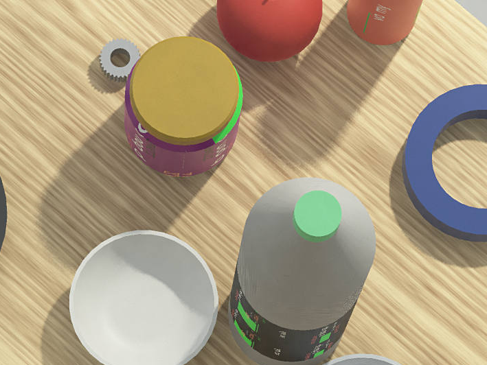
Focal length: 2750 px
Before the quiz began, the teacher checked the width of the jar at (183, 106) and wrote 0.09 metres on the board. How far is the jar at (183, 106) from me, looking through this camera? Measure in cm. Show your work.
True span ~ 9.0 cm (from the question)
Endpoints: (124, 106), (241, 106)
Span in the image = 241 - 124 = 117 px
Depth = focal length * true span / span in the image = 2750 * 9.0 / 117 = 211.5 cm
